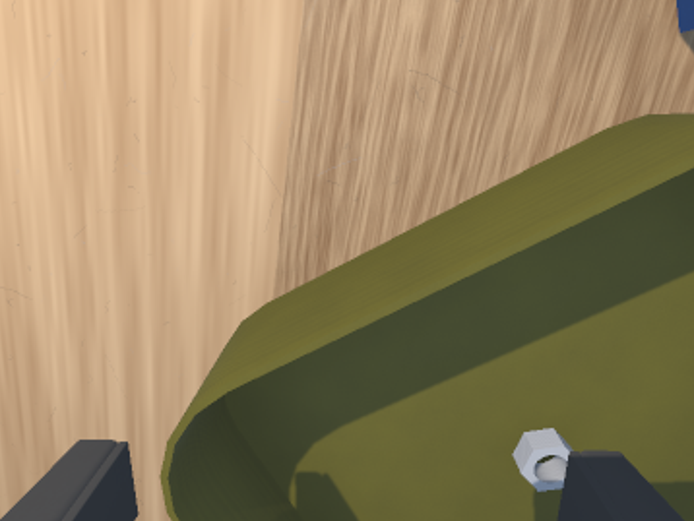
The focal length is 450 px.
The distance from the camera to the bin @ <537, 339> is 166 millimeters.
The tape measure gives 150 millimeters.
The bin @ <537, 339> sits 150 millimeters from the camera.
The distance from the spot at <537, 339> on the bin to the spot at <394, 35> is 105 millimeters.
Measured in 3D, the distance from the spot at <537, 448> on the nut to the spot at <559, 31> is 130 millimeters.
